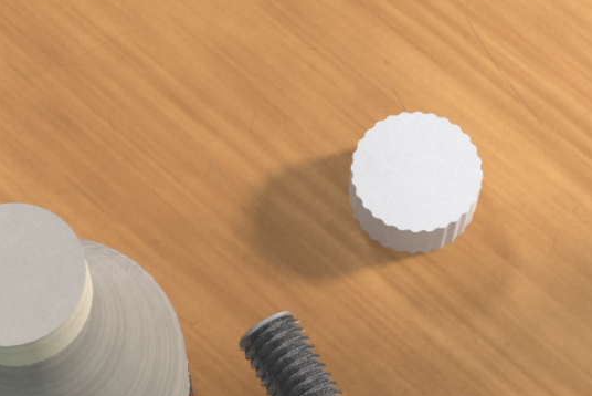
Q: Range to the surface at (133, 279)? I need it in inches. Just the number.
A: 15.3
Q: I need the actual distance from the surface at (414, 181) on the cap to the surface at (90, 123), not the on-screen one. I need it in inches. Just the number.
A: 4.4
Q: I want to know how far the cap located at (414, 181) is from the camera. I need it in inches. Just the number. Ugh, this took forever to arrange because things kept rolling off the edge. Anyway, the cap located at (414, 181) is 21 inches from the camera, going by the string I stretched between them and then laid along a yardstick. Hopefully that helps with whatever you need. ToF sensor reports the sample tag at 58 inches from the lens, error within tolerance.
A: 21
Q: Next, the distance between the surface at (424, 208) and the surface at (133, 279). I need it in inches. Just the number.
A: 6.6
